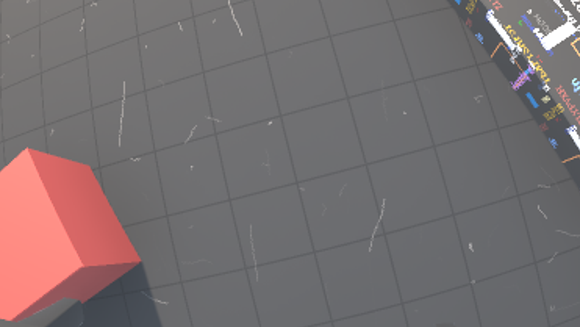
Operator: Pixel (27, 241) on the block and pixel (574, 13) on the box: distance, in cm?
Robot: Roughly 22.6 cm.
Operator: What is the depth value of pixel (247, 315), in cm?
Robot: Roughly 18.7 cm.
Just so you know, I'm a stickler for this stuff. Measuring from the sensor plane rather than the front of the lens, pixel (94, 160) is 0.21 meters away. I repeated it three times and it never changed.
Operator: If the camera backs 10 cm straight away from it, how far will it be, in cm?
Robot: 31 cm.
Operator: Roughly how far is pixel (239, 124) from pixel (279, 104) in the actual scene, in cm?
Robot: Roughly 1.9 cm.
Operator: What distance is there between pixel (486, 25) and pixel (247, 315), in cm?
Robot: Roughly 15.3 cm.
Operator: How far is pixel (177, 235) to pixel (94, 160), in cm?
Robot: Roughly 5.4 cm.
